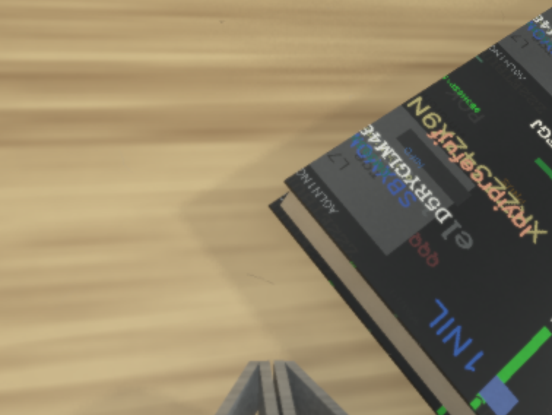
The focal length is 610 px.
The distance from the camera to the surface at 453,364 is 11.6 cm.
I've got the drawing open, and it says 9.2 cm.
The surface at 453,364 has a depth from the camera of 9.2 cm.
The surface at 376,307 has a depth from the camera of 9.9 cm.
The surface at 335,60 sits 12.4 cm from the camera.
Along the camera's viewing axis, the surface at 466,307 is 9.7 cm out.
